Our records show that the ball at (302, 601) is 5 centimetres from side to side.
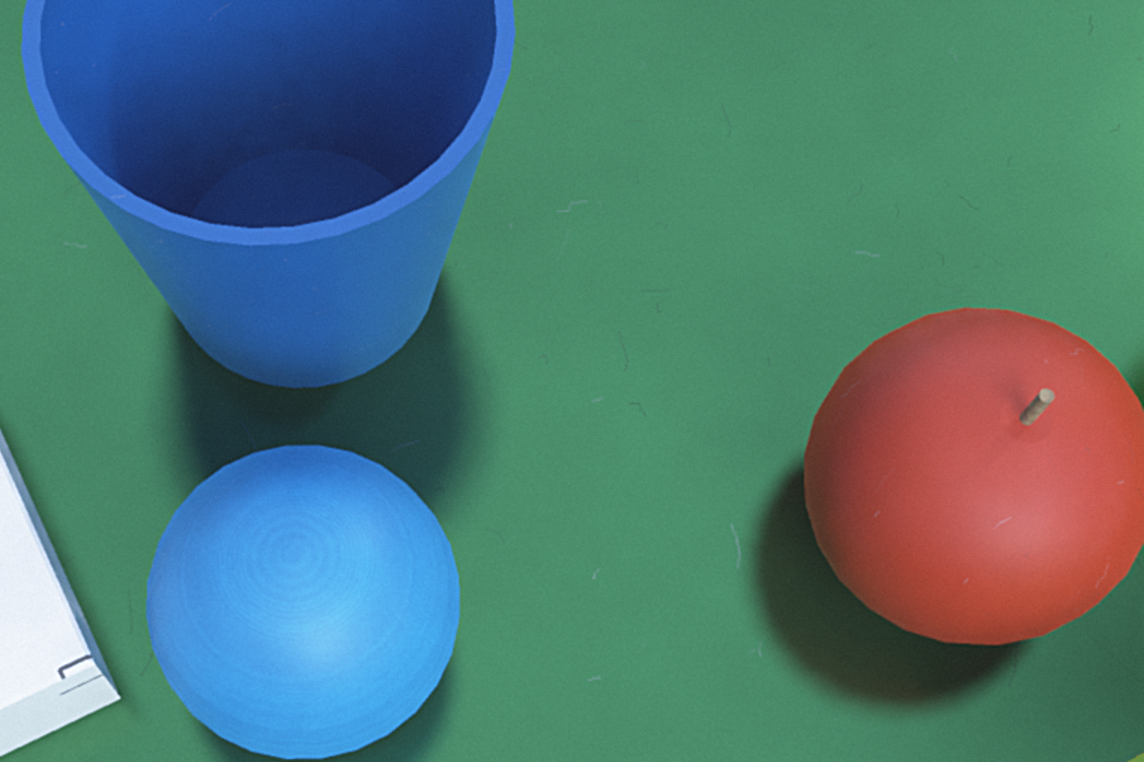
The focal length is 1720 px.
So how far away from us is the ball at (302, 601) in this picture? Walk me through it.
True size ≈ 5.0 cm (given)
Edge pixels: (163, 671), (443, 531)
Size in the image = √((443 - 163)² + (671 - 531)²) = 313 px
Depth = focal length · true size / size in the image = 1720 · 5.0 / 313 = 27.5 cm
